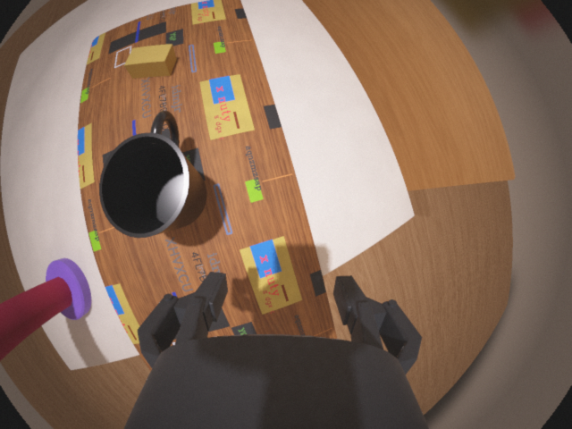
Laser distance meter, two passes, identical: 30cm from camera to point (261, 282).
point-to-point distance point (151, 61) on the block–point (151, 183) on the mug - 19.8cm
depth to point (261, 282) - 30cm
